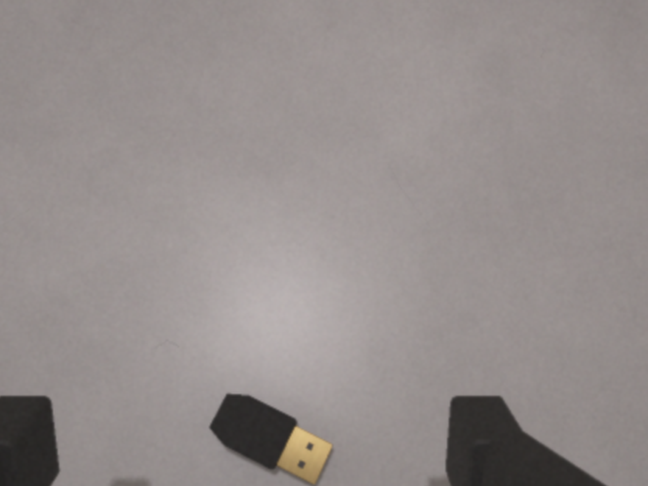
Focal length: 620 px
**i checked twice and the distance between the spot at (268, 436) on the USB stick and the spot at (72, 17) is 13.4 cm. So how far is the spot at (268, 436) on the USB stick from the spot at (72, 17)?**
13.4 cm.

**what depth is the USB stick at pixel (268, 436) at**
14 cm.

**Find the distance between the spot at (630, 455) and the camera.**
14.7 cm.

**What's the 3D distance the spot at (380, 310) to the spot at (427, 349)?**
1.5 cm.

